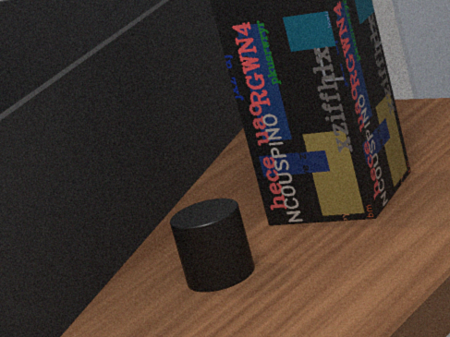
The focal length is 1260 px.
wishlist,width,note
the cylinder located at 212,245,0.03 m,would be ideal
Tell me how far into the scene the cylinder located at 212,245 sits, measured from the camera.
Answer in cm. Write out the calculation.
Real size ≈ 3.7 cm
Opposite edges: (179, 254), (246, 236)
Size in the image = sqrt((246 - 179)^2 + (254 - 236)^2) = 69 px
Distance from the camera = focal length * real size / size in the image = 1260 * 3.7 / 69 = 67.6 cm
